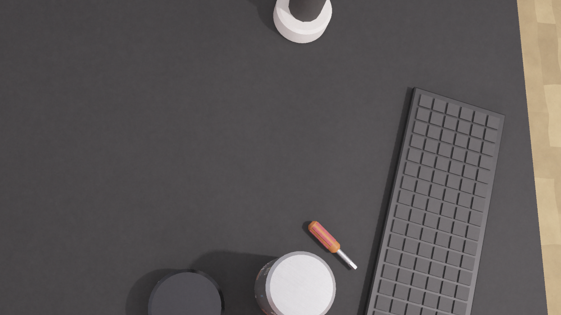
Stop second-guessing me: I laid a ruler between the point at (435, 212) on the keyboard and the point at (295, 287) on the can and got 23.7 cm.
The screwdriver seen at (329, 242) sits 74.2 cm from the camera.
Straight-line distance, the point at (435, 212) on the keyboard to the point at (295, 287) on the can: 23.7 cm.
